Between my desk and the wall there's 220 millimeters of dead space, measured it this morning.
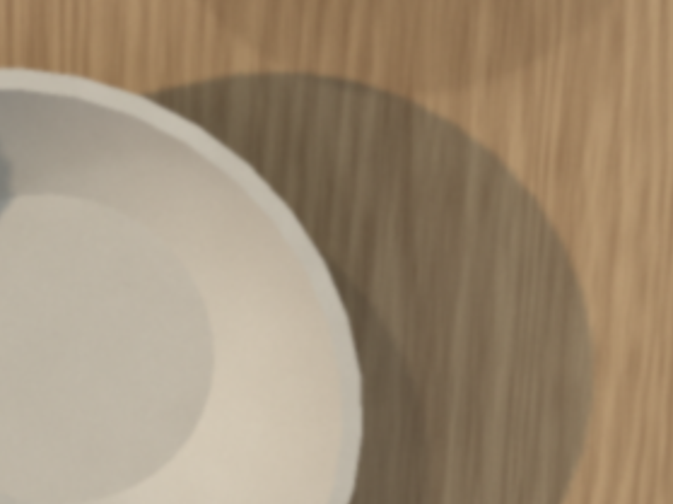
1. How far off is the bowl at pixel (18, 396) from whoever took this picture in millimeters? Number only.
247
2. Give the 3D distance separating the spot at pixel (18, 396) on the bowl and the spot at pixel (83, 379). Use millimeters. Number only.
12
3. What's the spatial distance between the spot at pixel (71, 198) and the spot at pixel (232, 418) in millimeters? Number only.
45
